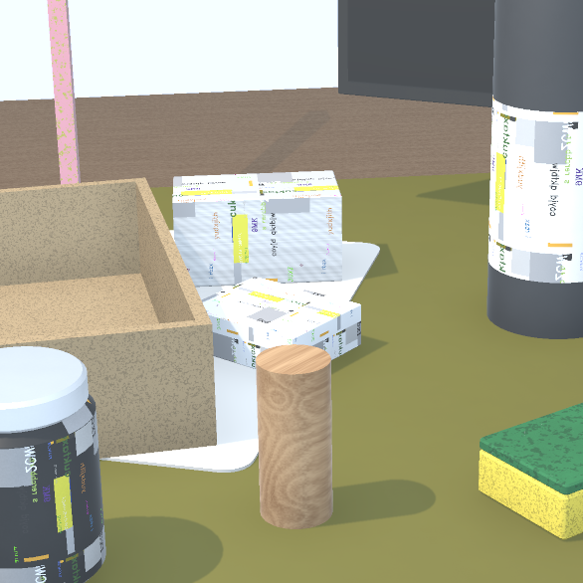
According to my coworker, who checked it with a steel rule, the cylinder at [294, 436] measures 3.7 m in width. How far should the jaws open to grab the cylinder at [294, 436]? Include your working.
3.7 m can't be right, so I'll go by the picture.
Distance: about 75.4 cm
Endpoints: (258, 437), (331, 436)
Size in pixels = sqrt((331 - 258)^2 + (437 - 436)^2) = 73 px
Focal length: about 1480 px
Real size = distance * size in pixels / focal length = 75.4 * 73 / 1480 = 3.7 cm
